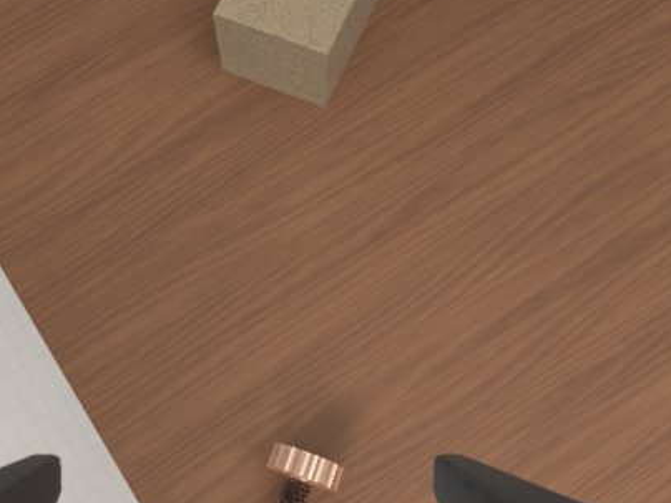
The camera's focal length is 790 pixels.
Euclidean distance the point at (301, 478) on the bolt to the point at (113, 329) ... 0.101 meters
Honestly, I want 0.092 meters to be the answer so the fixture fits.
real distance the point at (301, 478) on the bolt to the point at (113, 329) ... 0.101 meters
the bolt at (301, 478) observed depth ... 0.283 meters
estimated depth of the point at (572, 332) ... 0.327 meters
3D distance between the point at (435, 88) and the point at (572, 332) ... 0.124 meters
